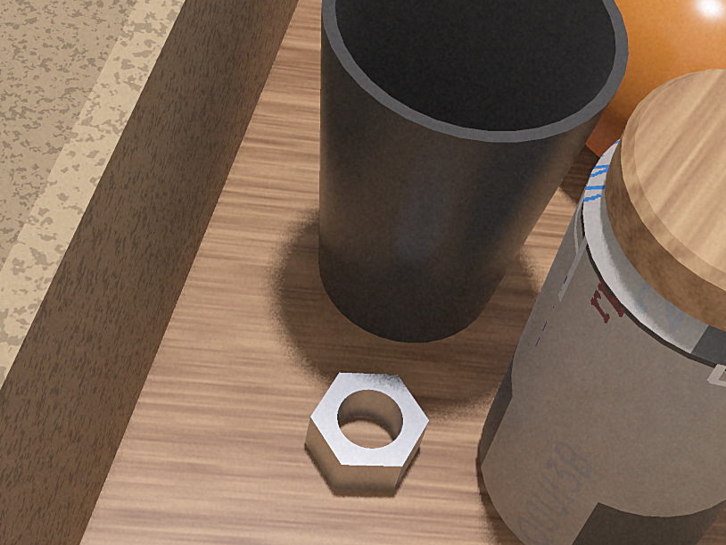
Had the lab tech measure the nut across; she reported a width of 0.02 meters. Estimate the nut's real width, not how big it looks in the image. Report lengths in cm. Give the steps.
Real size: about 2.0 cm (your figure)
Answer: 2.0 cm
